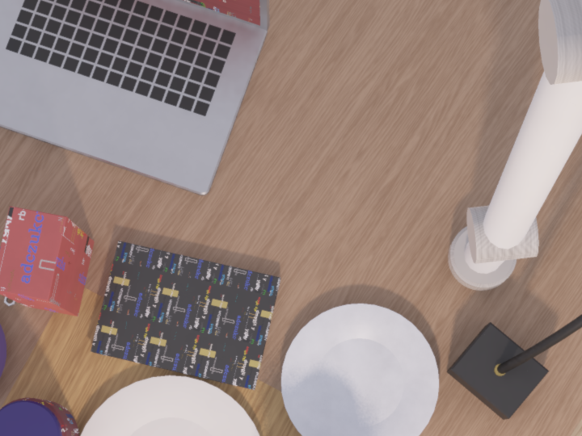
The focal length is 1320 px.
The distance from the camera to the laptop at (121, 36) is 1.631 metres.
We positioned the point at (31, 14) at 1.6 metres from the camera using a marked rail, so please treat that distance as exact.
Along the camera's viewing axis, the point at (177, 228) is 1.563 metres out.
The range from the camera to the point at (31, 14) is 1.6 metres.
